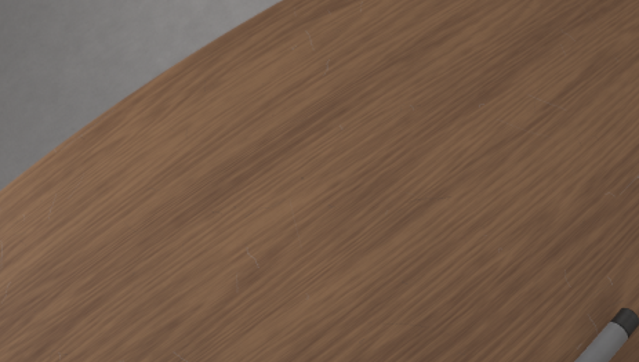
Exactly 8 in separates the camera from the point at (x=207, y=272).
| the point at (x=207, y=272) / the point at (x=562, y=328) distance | 5 in |
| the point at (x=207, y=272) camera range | 8 in |
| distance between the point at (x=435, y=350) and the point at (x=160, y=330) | 4 in |
